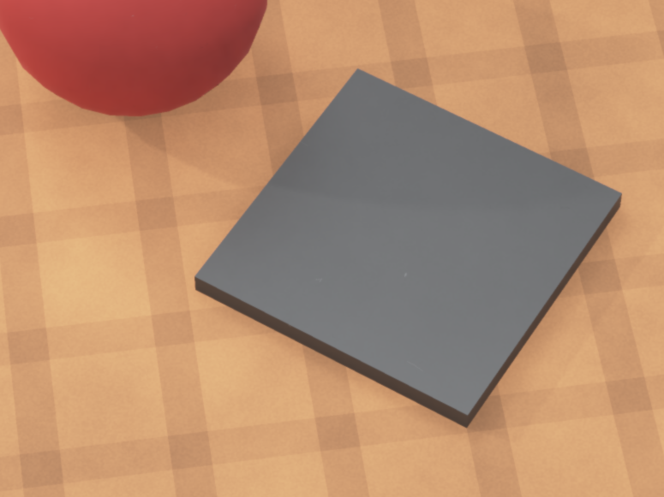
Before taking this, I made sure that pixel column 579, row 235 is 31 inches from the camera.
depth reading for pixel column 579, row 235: 31 inches
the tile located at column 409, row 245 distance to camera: 31 inches
